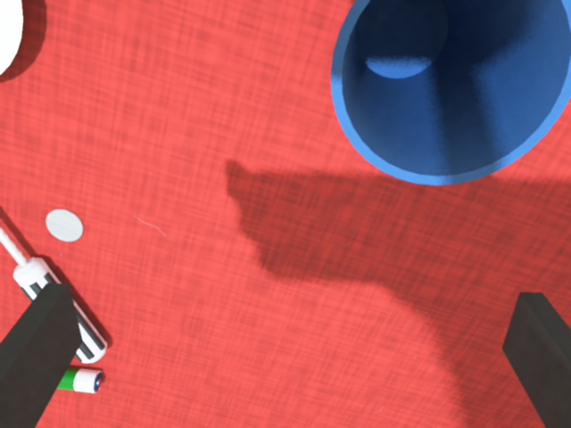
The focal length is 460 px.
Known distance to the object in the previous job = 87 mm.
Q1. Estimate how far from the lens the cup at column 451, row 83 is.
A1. ~184 mm

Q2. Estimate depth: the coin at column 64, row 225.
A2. ~264 mm

